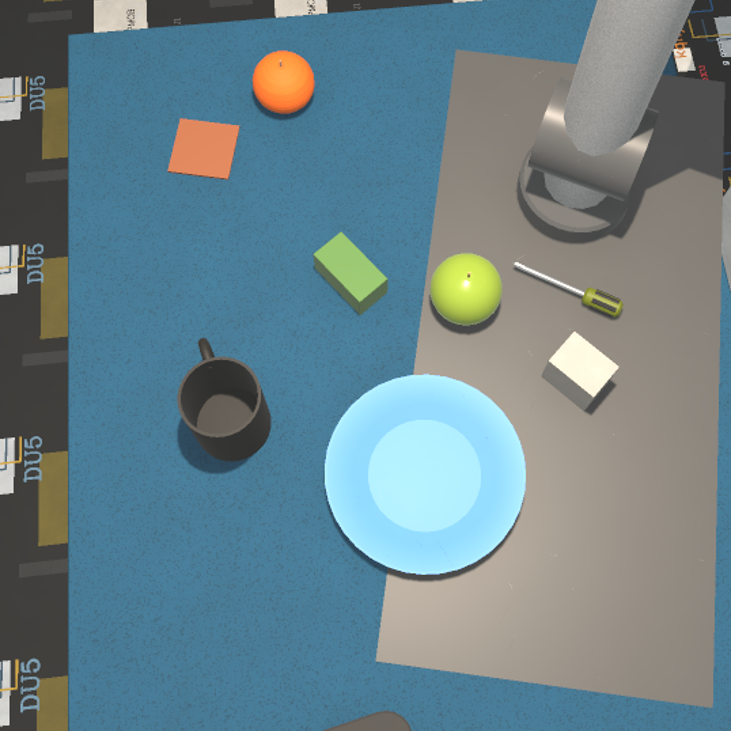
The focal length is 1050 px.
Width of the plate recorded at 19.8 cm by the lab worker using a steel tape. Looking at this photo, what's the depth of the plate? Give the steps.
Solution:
Physical span = 19.8 cm (from the question)
Endpoints: (325, 474), (525, 474)
Apparent span = 525 - 325 = 200 px
Distance from the camera = focal length · physical span / apparent span = 1050 · 19.8 / 200 = 104.0 cm
